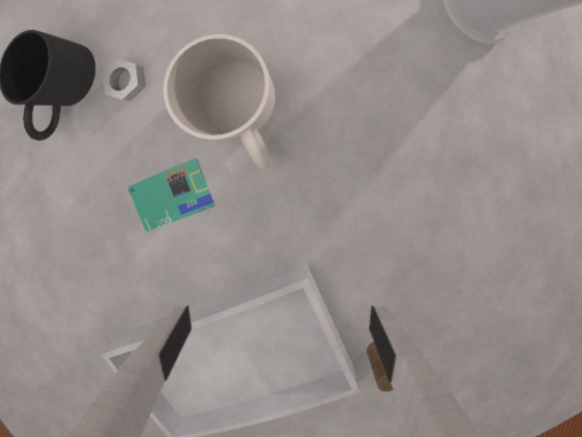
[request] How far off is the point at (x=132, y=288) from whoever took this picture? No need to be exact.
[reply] approximately 0.38 metres
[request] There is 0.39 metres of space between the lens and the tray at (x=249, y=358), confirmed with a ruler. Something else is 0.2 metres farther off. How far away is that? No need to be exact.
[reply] 0.59 metres
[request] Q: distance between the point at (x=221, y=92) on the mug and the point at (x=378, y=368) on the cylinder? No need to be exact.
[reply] approximately 0.33 metres
